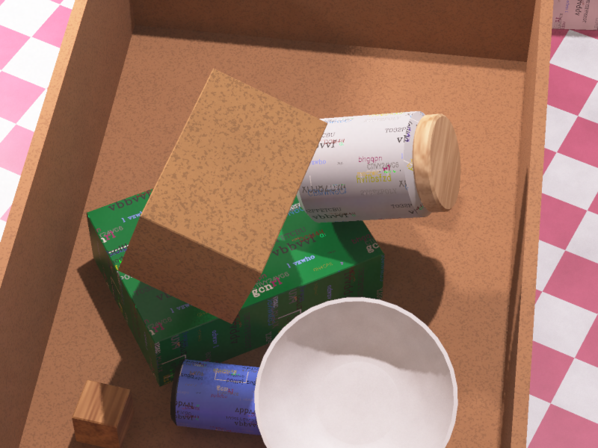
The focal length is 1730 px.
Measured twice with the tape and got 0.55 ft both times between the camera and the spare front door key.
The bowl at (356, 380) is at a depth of 4.4 ft.
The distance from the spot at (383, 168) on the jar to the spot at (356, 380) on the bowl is 0.5 ft.
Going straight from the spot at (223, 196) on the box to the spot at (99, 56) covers 1.1 ft.
